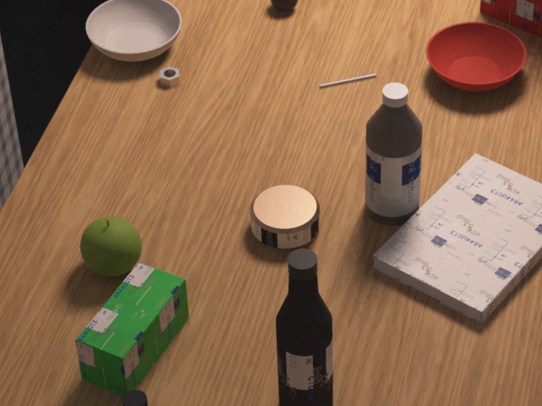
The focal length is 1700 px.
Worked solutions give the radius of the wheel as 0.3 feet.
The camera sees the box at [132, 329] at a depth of 6.2 feet.
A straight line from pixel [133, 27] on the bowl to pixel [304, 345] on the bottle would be 2.5 feet long.
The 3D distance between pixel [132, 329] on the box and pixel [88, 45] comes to 6.6 feet.
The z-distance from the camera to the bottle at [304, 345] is 5.8 feet.
